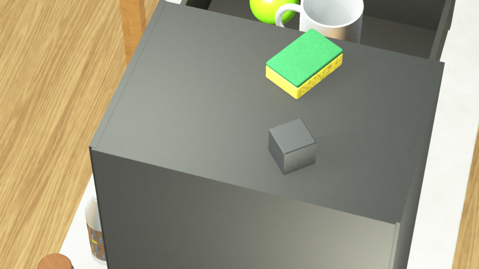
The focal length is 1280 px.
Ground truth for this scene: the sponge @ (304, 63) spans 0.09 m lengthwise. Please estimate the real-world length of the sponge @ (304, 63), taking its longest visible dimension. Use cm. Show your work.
Physical size = 9.0 cm, as given
Answer: 9.0 cm
